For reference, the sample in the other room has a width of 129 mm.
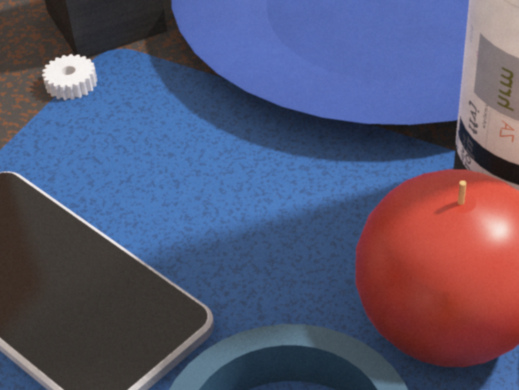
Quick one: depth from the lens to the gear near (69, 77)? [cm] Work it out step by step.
True span ≈ 2.6 cm
Edge pixels: (44, 82), (94, 71)
Span in pixels = sqrt((94 - 44)^2 + (82 - 71)^2) = 51 px
Focal length ≈ 1100 px
Distance = focal length * true span / span in pixels = 1100 * 2.6 / 51 = 56.1 cm
